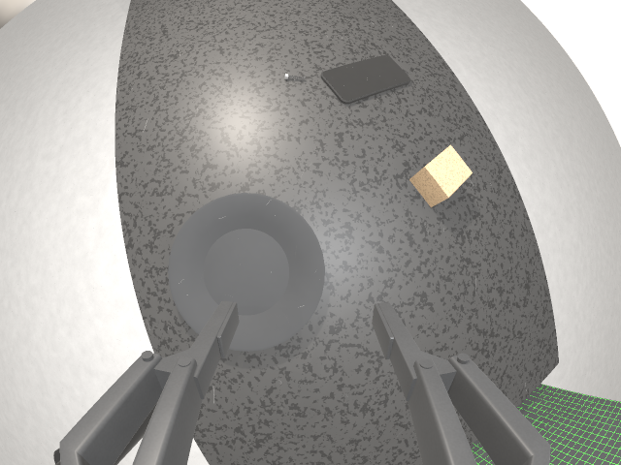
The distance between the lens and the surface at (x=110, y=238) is 0.869 m.
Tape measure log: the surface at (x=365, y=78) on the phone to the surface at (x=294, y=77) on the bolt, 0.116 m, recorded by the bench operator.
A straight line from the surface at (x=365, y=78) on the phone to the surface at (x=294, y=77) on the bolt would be 0.116 m long.
